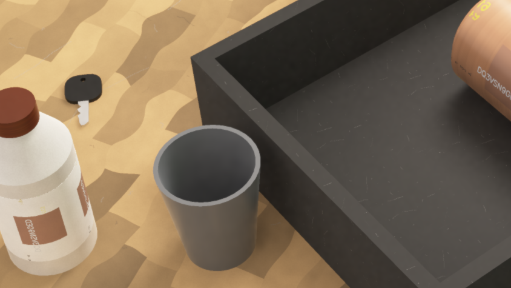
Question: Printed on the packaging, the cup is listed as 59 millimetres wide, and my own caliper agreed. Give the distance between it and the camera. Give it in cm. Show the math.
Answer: Real size ≈ 5.9 cm (from the question)
Opposite edges: (162, 197), (258, 197)
Size in pixels = 258 - 162 = 96 px
Focal length ≈ 1380 px
Depth = focal length * real size / size in pixels = 1380 * 5.9 / 96 = 84.8 cm
